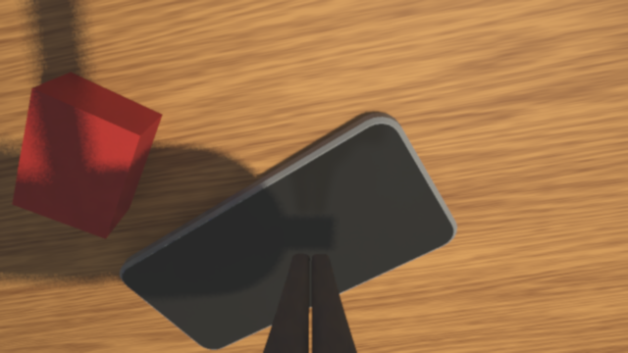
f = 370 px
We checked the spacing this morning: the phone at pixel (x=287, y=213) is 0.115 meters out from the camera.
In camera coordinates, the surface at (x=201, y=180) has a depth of 0.116 meters.
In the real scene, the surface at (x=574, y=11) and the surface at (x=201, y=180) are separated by 0.112 meters, point to point.
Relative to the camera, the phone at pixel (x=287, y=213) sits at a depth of 0.115 meters.
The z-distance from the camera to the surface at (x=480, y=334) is 0.152 meters.
